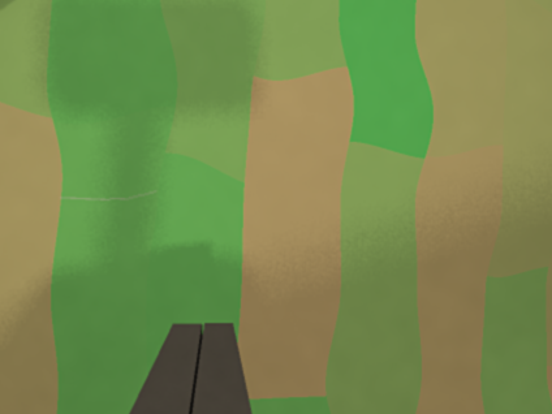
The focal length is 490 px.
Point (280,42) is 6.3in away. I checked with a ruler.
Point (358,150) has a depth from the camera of 6.7in.
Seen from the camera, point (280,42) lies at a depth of 6.3in.
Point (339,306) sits 6.6in from the camera.
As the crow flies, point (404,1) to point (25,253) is 5.9in.
